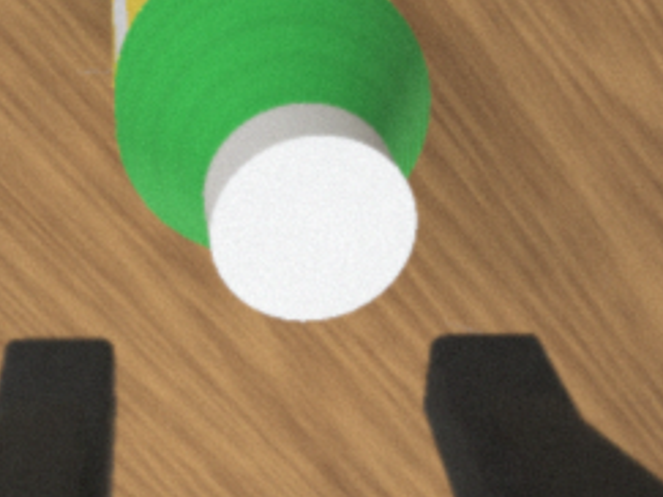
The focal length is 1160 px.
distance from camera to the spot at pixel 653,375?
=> 38.5 cm
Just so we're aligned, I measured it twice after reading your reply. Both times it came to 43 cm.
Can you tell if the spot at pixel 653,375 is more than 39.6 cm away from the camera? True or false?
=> true
